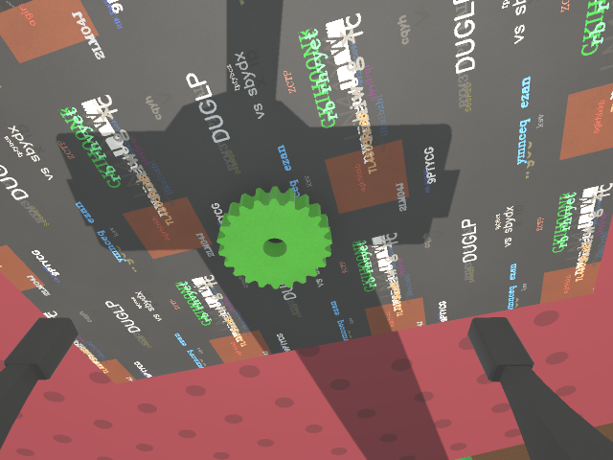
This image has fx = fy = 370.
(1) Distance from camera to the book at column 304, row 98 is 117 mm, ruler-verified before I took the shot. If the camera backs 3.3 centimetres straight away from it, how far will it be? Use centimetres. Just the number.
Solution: 15
